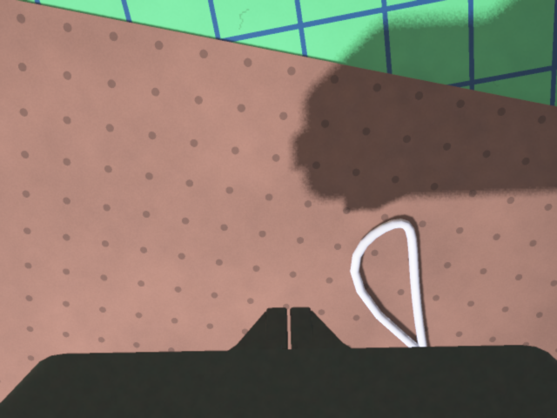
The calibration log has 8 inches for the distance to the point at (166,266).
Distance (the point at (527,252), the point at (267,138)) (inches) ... 6
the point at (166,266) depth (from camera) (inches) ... 8
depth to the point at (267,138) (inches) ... 7
